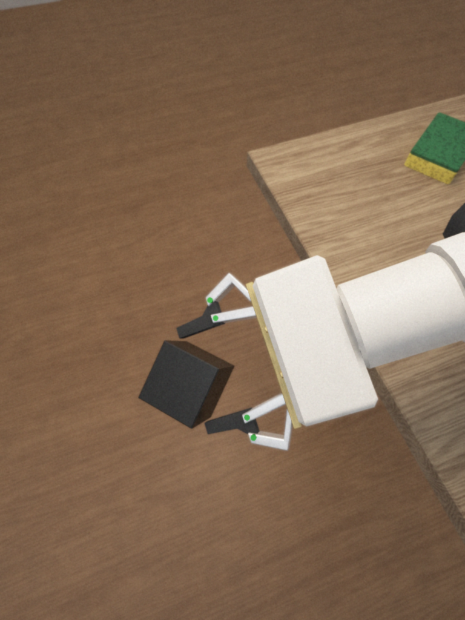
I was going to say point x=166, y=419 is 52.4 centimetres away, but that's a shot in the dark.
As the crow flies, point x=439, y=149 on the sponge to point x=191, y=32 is 235.6 centimetres.
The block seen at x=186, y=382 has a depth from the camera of 27.5 centimetres.
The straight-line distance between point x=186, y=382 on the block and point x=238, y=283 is 8.5 centimetres.
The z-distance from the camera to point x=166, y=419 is 119.2 centimetres.
